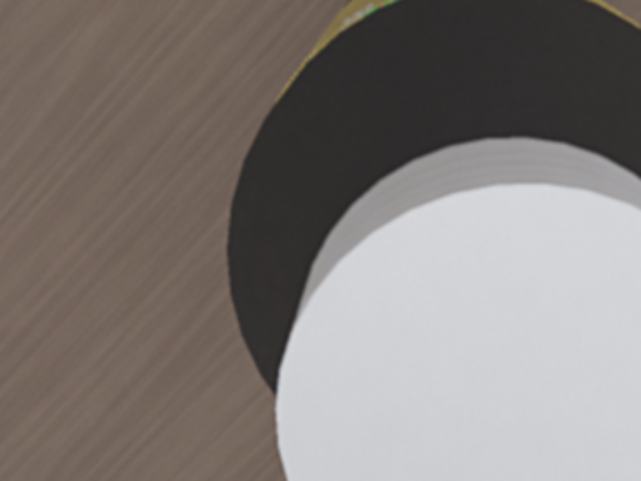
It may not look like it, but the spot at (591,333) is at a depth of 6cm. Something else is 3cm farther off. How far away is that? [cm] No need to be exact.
9cm
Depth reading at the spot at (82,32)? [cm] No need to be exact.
15cm
